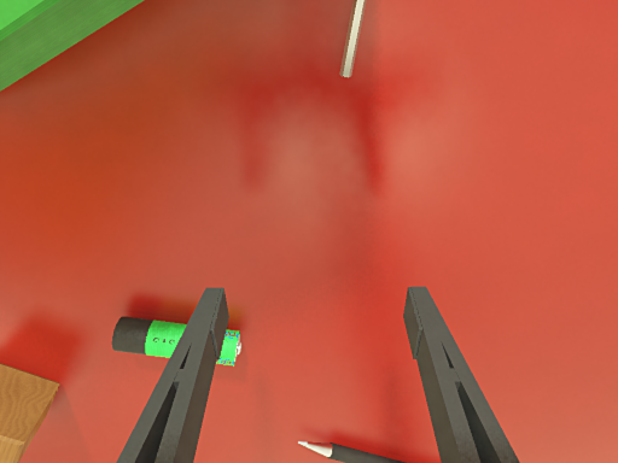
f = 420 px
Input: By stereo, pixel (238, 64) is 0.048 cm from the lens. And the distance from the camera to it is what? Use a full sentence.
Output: It looks closer to 12.1 cm, so I'd double-check that 0.048 cm.
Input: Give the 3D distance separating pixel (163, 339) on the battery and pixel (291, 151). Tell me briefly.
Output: It's about 9.4 cm.
